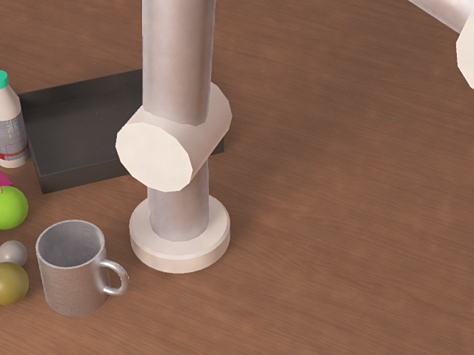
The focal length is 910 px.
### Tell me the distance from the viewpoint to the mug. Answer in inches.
The mug sits 45.3 inches from the camera.

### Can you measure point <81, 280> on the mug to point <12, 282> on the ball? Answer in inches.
The direct distance between point <81, 280> on the mug and point <12, 282> on the ball works out to 3.7 inches.

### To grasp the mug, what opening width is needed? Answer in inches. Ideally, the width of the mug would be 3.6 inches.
Edge to edge, the mug spans 3.7 inches.

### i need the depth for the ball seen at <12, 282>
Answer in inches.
The distance from the camera to the ball seen at <12, 282> is 46.1 inches.

